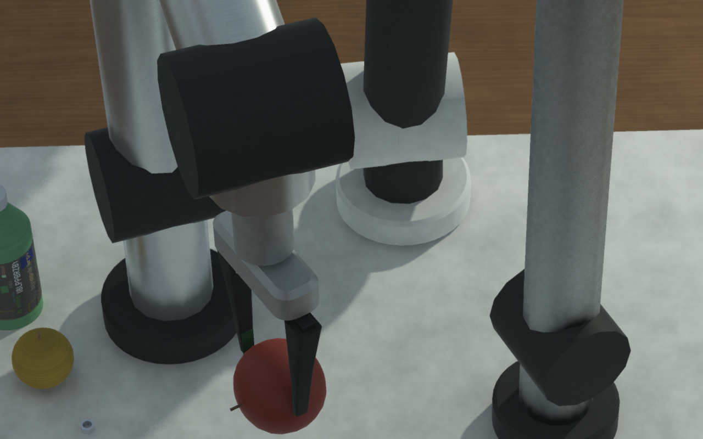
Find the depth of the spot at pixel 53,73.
3.67 meters
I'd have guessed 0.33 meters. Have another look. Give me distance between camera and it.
3.67 meters
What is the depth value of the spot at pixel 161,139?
2.25 meters
